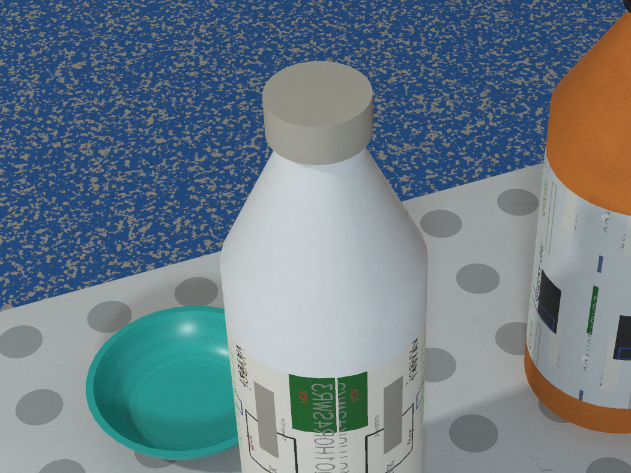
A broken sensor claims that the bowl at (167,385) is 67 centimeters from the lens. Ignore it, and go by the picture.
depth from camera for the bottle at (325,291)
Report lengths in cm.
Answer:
39.1
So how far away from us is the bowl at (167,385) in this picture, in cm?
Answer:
56.3
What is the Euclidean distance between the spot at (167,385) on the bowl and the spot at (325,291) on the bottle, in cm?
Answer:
18.8
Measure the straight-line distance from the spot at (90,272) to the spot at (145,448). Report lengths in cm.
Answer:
138
